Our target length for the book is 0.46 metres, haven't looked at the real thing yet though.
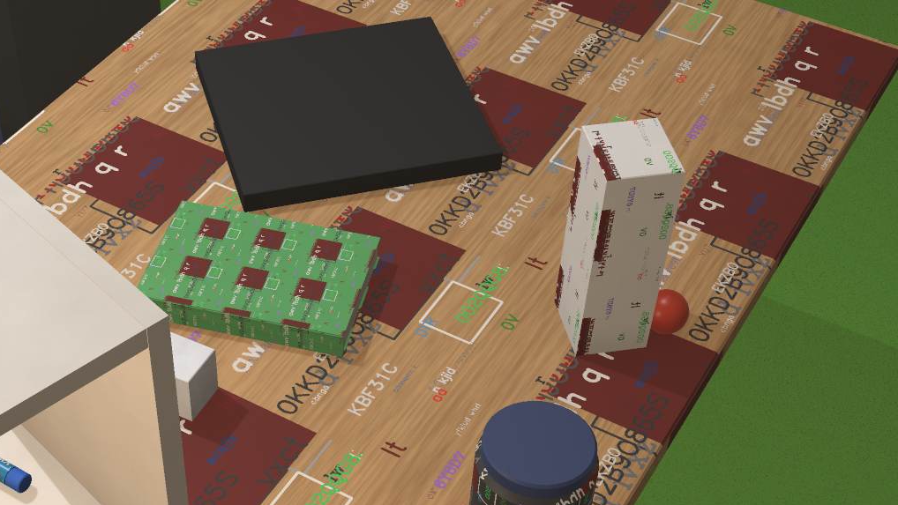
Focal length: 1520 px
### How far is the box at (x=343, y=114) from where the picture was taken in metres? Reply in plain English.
The depth is 1.53 metres.

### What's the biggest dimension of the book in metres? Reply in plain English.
My estimate is 0.2 metres.

